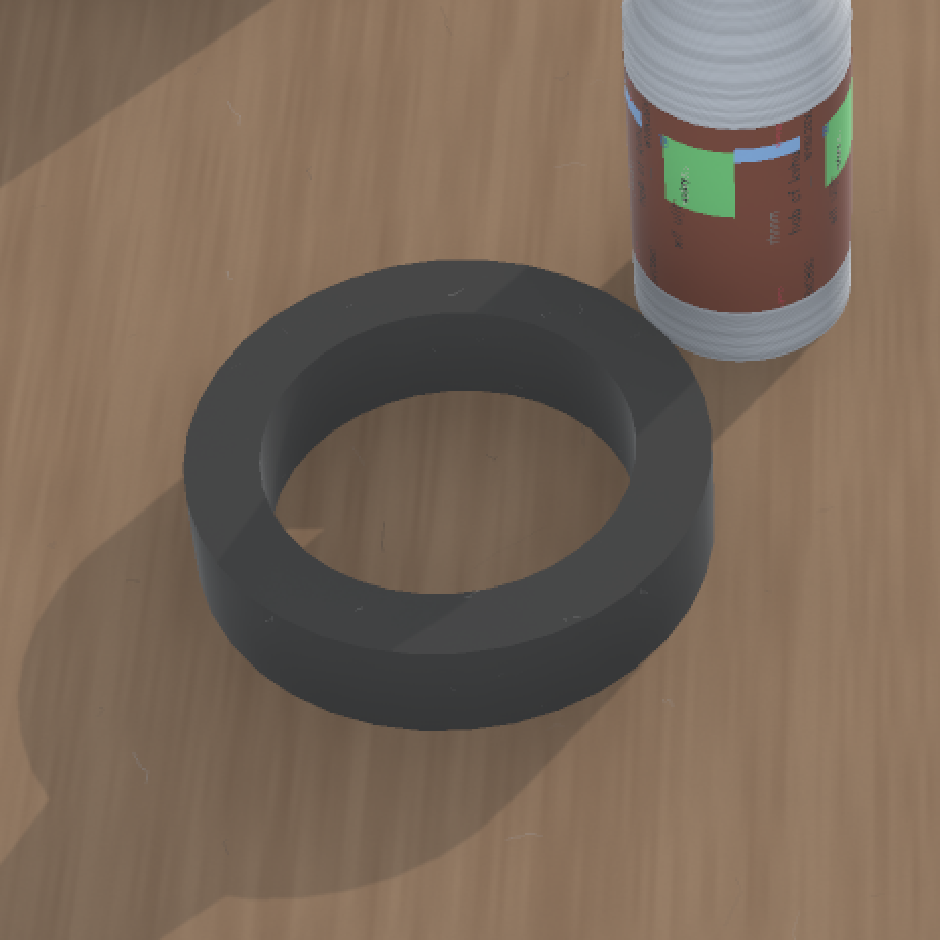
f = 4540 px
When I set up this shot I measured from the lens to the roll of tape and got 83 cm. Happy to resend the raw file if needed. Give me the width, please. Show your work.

Depth ≈ 83.0 cm (from the question)
Opposite edges: (190, 530), (713, 460)
Apparent span = √((713 − 190)² + (530 − 460)²) = 528 px
Real span = depth × apparent span ÷ focal length = 83.0 × 528 ÷ 4540 = 9.7 cm
